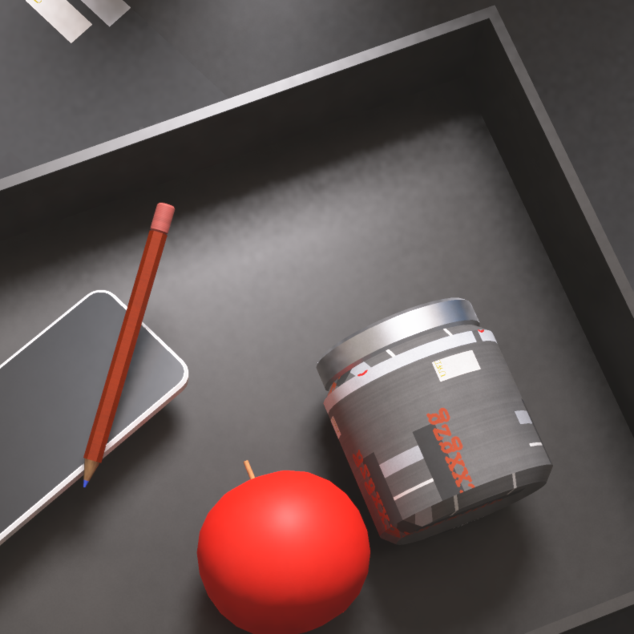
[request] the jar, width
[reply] The true width of the jar is 8.7 cm.
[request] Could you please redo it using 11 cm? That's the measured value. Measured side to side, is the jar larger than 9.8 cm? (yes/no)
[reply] yes
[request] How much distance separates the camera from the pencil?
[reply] The depth at the pencil is 112.2 cm.
